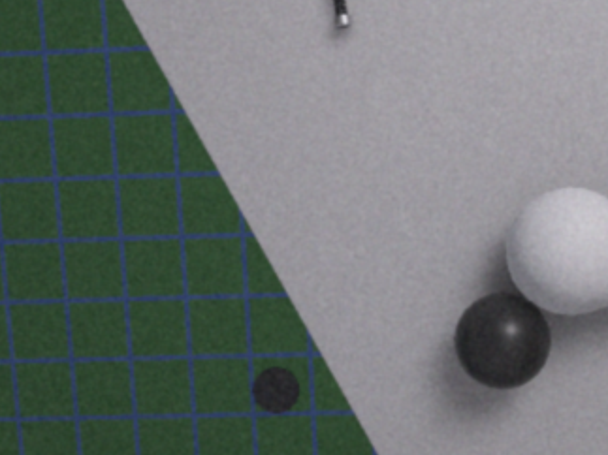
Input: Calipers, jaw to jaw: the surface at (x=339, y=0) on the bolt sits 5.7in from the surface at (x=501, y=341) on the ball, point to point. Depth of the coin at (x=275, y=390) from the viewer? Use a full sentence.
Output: The depth at the coin at (x=275, y=390) is 13.6in.
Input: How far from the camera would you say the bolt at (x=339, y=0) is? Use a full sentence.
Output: The depth of the bolt at (x=339, y=0) is 12.7in.
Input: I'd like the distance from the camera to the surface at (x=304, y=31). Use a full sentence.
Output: The surface at (x=304, y=31) sits 13.1in from the camera.
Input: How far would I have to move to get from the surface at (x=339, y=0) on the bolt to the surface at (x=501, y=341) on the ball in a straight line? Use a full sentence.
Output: A string stretched from the surface at (x=339, y=0) on the bolt to the surface at (x=501, y=341) on the ball would measure 5.7in.
